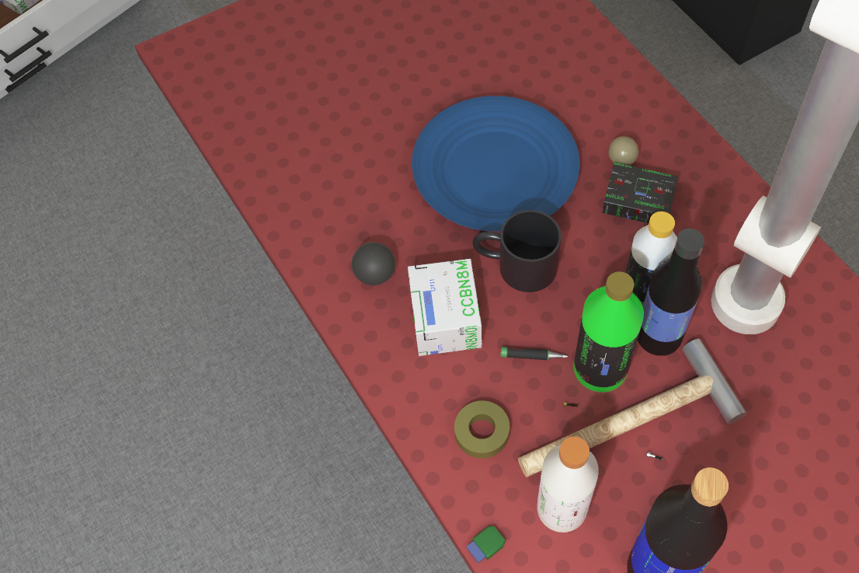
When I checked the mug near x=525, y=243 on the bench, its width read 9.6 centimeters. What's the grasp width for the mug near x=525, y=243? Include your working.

True size ≈ 9.6 cm (your figure)
No estimate is needed, so the answer is 9.6 cm.
